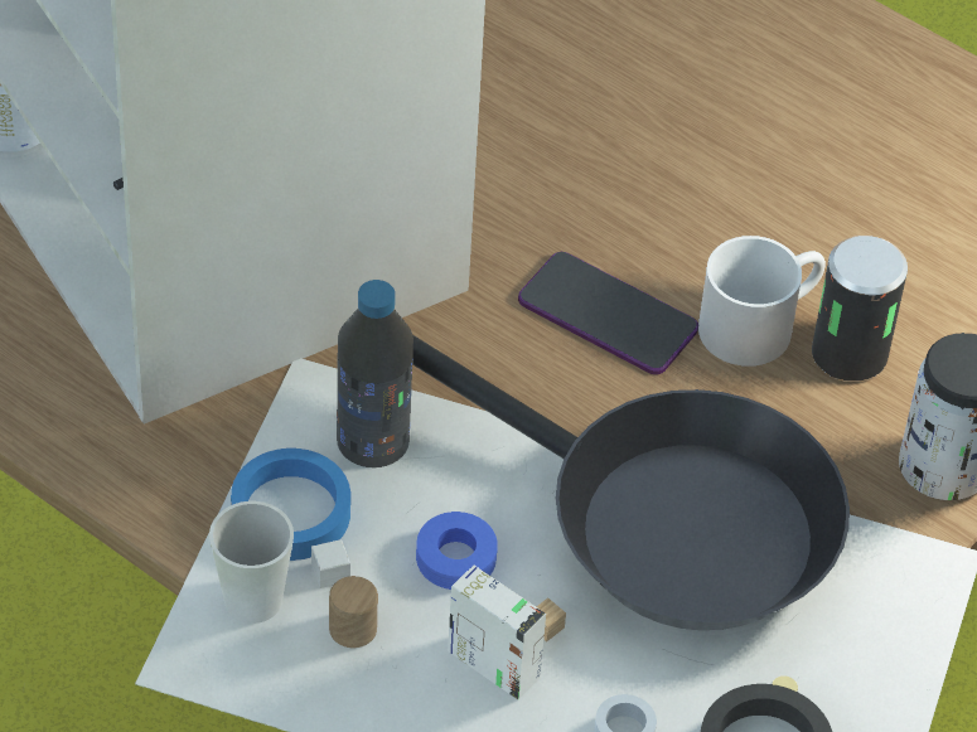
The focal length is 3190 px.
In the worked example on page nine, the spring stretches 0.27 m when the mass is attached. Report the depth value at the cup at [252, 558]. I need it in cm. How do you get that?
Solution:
Physical size ~ 10.0 cm
Opposite edges: (251, 502), (251, 623)
Size in pixels = 623 - 502 = 121 px
Distance = focal length * physical size / size in pixels = 3190 * 10.0 / 121 = 263.6 cm
